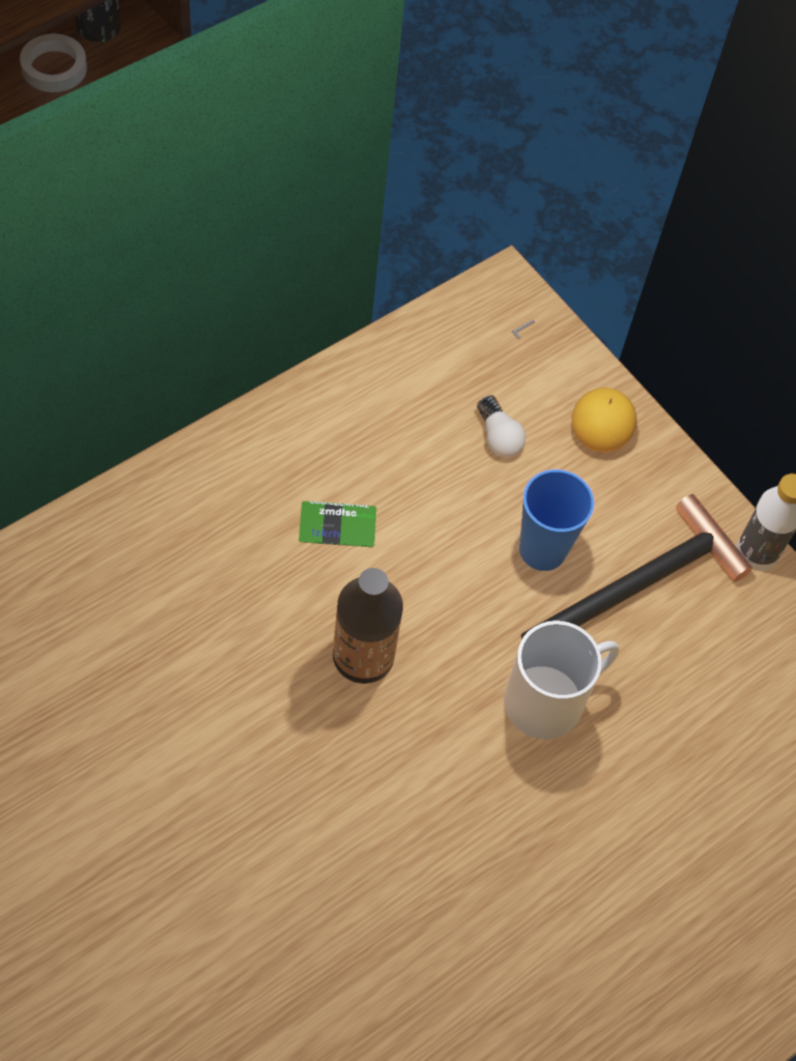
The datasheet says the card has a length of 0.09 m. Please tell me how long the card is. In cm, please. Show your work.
Physical span = 9.0 cm (given)
Answer: 9.0 cm
